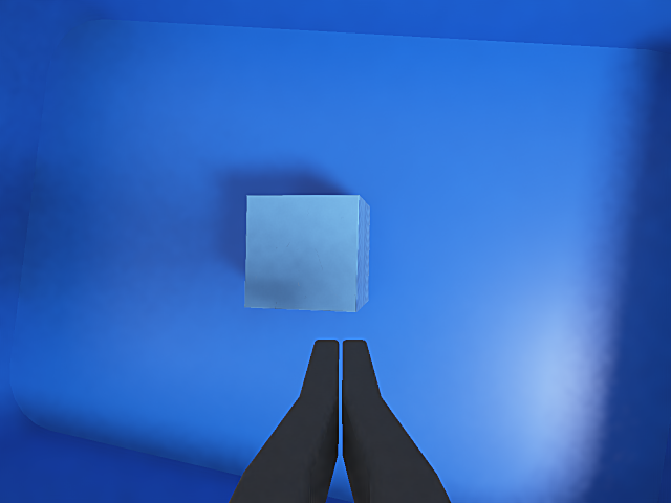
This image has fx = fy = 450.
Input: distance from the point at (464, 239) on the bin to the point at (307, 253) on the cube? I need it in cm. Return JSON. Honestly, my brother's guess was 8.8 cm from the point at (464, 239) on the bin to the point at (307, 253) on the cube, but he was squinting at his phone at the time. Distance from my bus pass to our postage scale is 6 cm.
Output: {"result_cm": 7.1}
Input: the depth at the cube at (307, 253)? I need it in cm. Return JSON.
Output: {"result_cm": 15.9}
